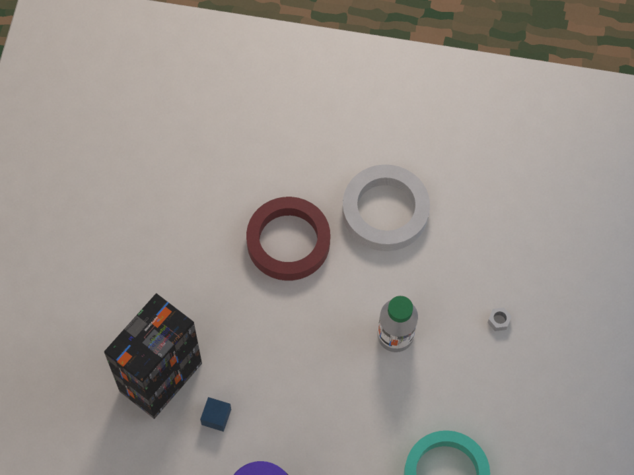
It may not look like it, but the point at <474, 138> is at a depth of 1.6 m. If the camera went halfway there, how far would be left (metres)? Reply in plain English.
Going by the figure you gave, it's 0.8 m.
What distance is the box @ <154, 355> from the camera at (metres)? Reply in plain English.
1.36 m.
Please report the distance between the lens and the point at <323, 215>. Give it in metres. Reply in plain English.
Depth: 1.54 m.
